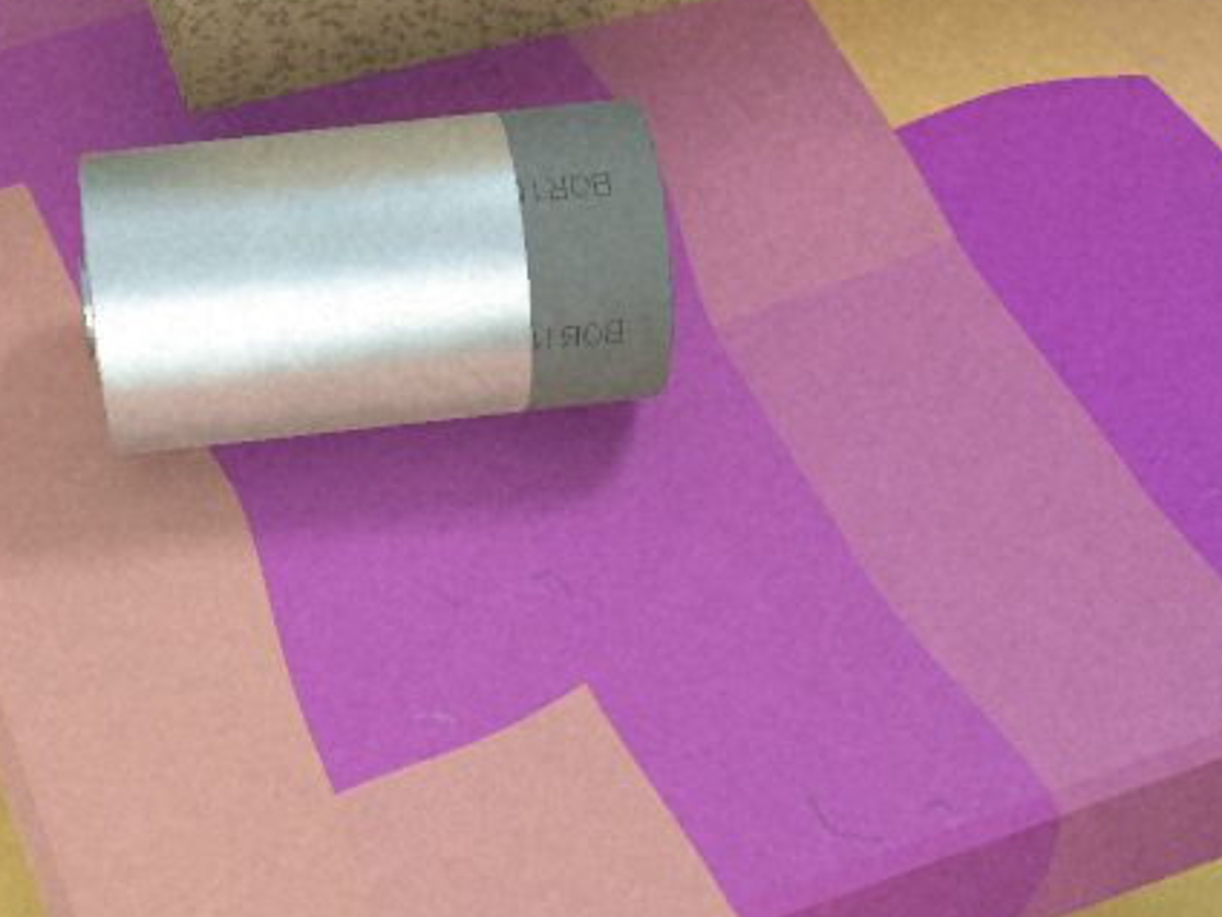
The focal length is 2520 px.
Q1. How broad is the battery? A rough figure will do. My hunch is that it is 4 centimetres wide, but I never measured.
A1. around 3 centimetres

